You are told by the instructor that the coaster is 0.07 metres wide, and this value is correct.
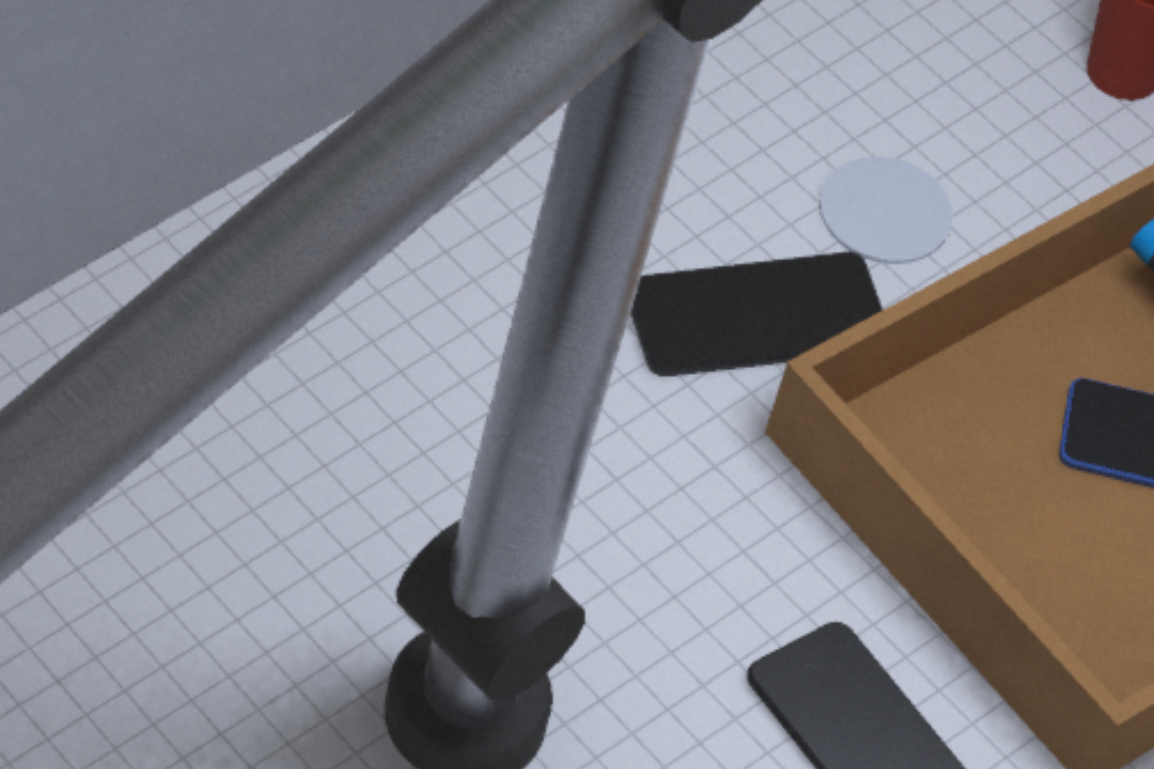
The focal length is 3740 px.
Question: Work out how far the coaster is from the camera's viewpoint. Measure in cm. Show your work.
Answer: Physical size = 7.0 cm, as given
Edge pixels: (820, 210), (950, 210)
Size in the image = 950 - 820 = 130 px
Depth = focal length * physical size / size in the image = 3740 * 7.0 / 130 = 201.4 cm
